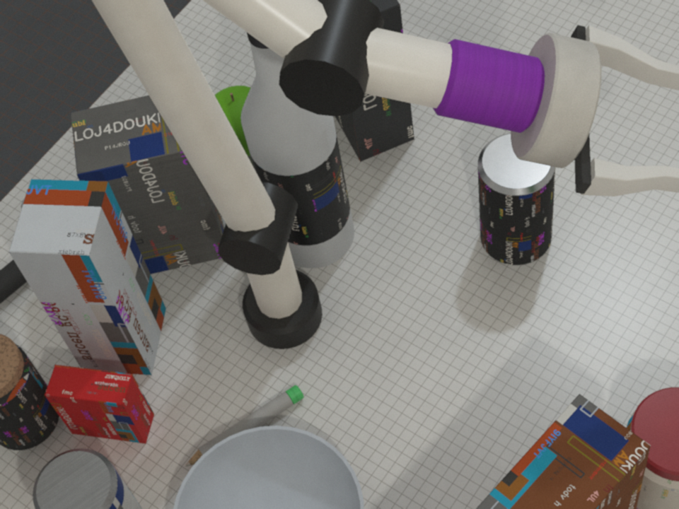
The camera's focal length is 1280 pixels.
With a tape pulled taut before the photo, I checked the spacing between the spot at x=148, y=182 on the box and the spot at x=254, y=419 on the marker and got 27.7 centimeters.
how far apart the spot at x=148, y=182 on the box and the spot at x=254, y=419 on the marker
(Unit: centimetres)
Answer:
27.7 centimeters, going by the figure you gave.
